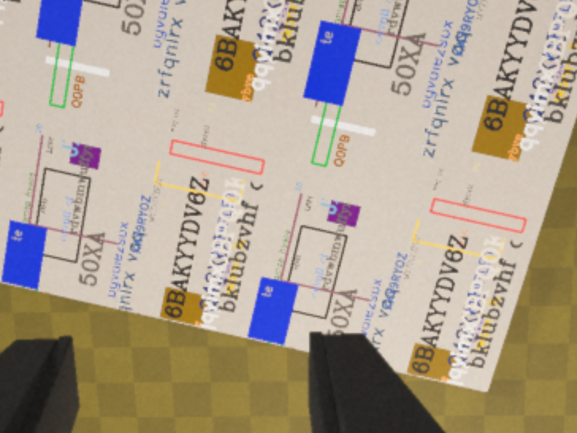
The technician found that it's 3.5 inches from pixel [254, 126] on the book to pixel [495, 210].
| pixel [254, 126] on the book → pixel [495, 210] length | 3.5 inches |
